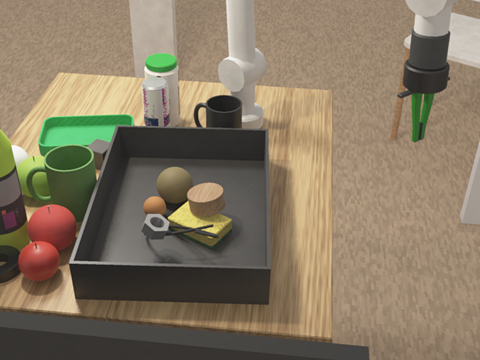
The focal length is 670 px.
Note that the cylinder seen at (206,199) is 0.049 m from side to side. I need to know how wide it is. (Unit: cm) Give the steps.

Real span = 4.9 cm, as given
There's nothing to calculate: the width is 4.9 cm.
